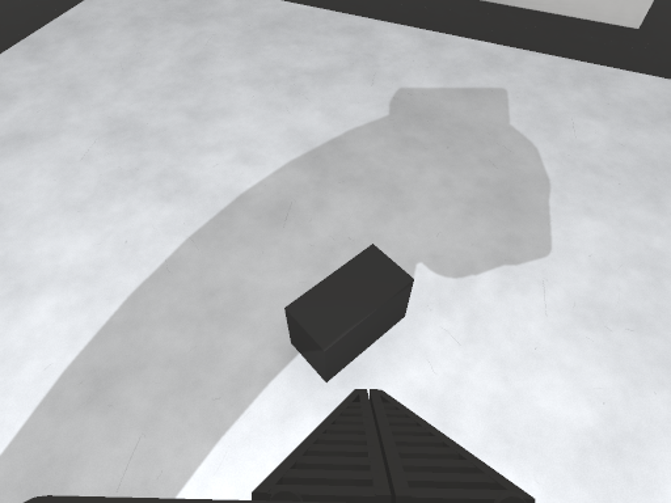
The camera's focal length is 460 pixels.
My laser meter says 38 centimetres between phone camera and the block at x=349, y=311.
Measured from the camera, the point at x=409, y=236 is 51.6 centimetres away.
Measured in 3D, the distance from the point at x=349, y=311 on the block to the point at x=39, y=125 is 54.3 centimetres.
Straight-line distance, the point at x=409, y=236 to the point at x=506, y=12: 280.9 centimetres.
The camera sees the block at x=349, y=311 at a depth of 38 centimetres.
